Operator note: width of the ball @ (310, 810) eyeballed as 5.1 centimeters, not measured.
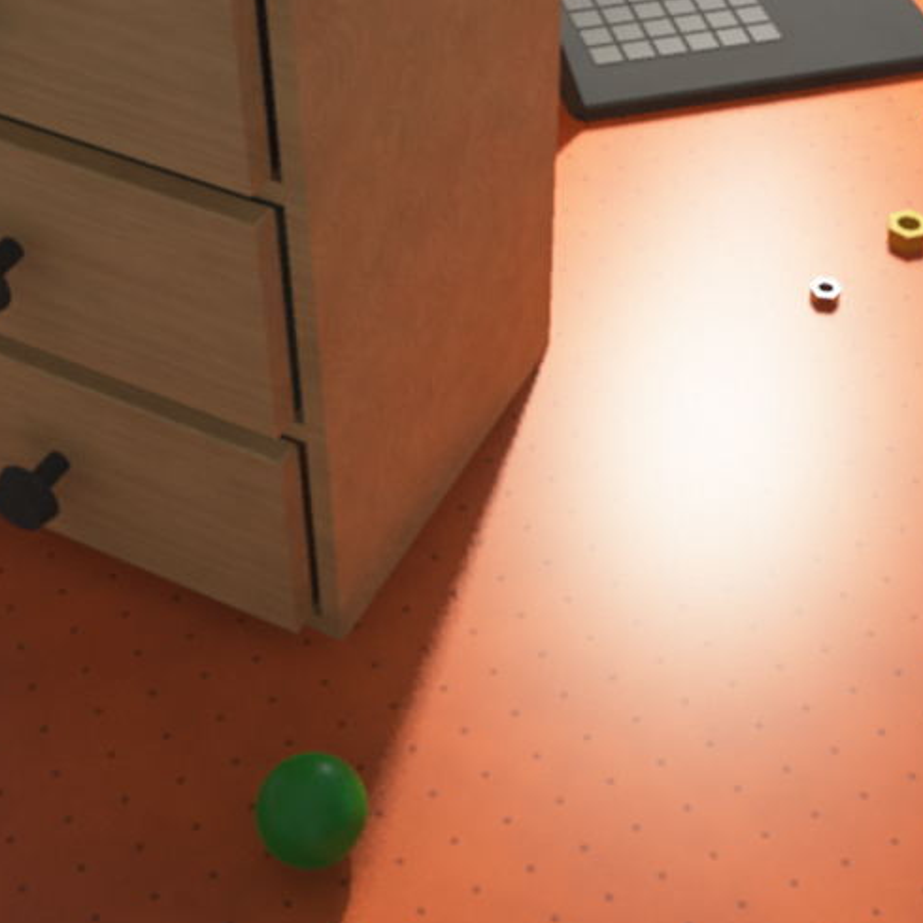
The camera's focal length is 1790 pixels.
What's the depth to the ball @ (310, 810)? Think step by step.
True size ≈ 3.8 cm
Edges: (270, 852), (352, 770)
Apparent size = sqrt((352 - 270)^2 + (852 - 770)^2) = 116 px
Distance from the camera = focal length * true size / apparent size = 1790 * 3.8 / 116 = 58.6 cm
